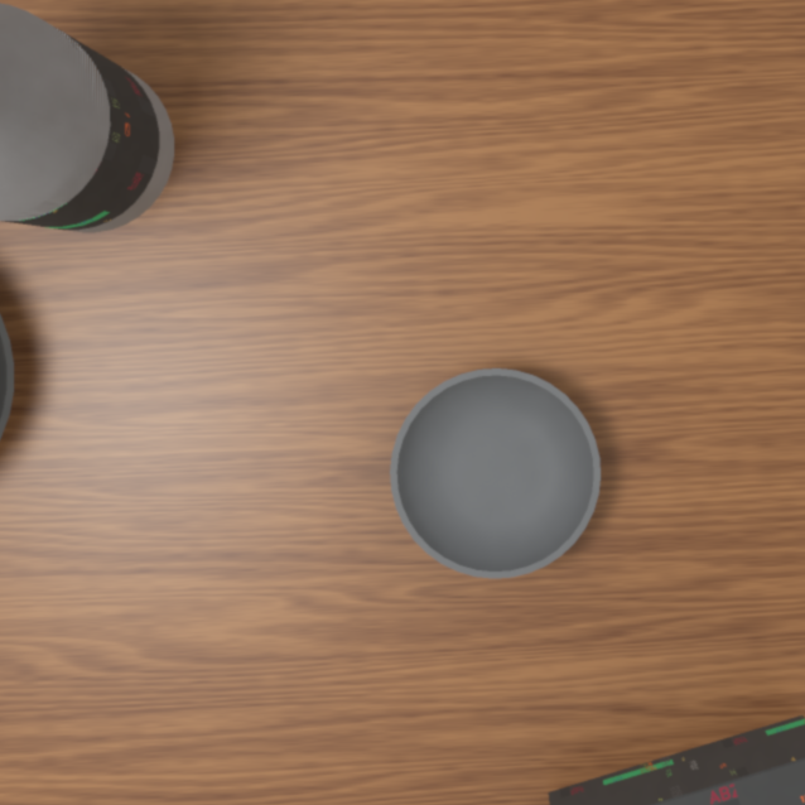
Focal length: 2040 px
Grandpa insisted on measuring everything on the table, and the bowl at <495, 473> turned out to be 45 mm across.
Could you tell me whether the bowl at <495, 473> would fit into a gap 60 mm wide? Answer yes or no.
yes
